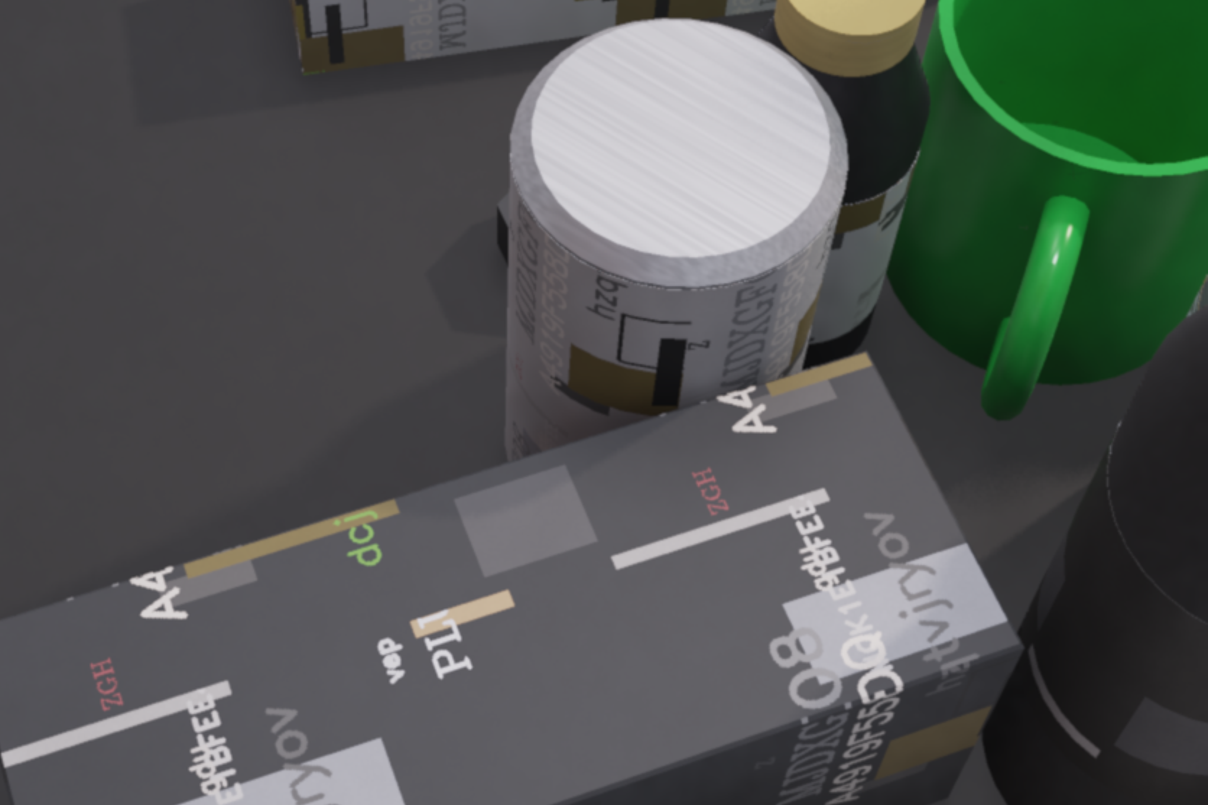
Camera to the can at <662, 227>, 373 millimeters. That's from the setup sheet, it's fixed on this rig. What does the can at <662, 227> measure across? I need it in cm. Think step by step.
Distance = 37.3 cm, as given
Edges: (508, 239), (829, 244)
Span in pixels = √((829 - 508)² + (244 - 239)²) = 321 px
Focal length ≈ 2160 px
Real span = distance · span in pixels / focal length = 37.3 · 321 / 2160 = 5.5 cm
